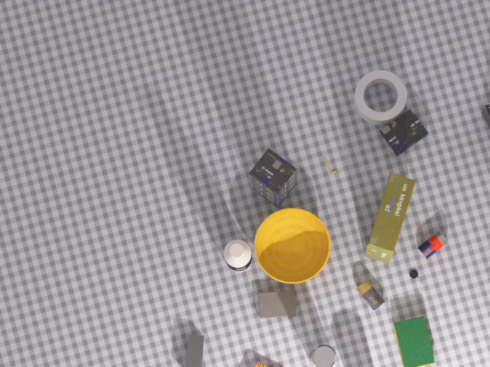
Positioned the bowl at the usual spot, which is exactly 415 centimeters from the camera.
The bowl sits 415 centimeters from the camera.
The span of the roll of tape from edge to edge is 12 centimeters.
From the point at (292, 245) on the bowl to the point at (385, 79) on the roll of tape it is 44 centimeters.
